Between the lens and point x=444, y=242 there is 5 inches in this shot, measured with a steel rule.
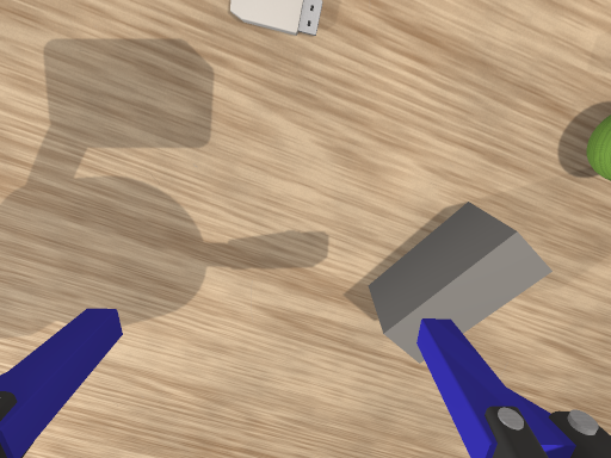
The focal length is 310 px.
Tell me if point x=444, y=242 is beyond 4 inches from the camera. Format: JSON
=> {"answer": true}
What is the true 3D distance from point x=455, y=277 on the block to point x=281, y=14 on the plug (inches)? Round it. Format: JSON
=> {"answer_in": 4}
